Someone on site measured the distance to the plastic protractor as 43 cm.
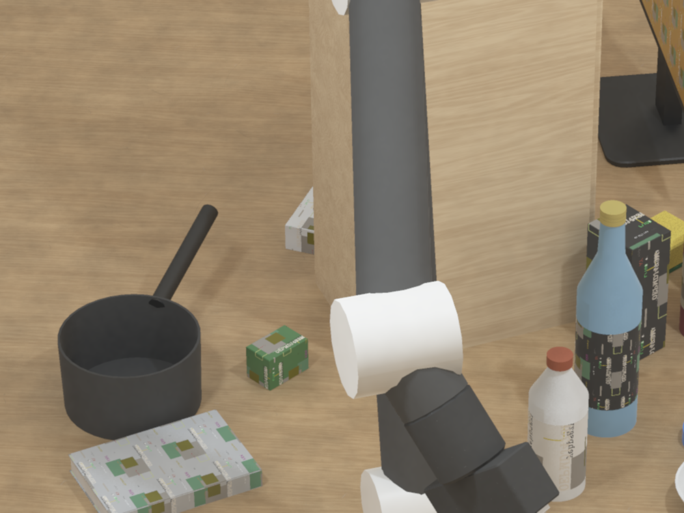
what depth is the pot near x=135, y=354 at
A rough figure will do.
395 cm
